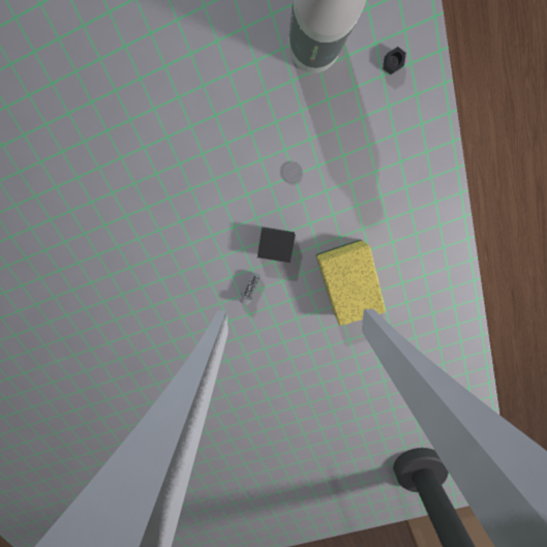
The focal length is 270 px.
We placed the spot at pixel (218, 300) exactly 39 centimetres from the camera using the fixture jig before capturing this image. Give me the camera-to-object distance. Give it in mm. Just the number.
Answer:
390
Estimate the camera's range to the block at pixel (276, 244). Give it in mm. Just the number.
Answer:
341
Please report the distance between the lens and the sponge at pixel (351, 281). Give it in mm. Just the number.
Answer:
346
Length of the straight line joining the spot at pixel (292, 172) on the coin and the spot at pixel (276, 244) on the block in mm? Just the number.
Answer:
89
